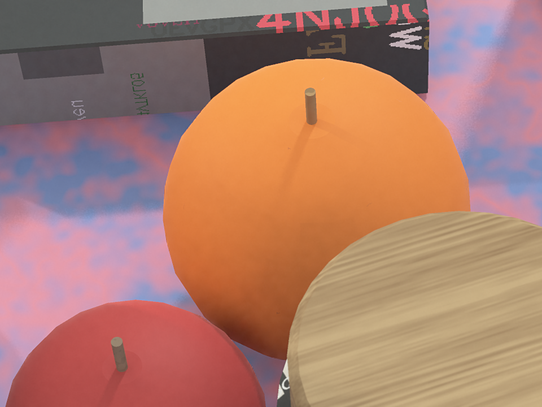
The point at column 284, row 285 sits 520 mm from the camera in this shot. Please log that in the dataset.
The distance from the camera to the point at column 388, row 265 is 425 mm.
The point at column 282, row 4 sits 616 mm from the camera.
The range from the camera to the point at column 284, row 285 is 520 mm.
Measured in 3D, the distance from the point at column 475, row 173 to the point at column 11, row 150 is 155 mm.
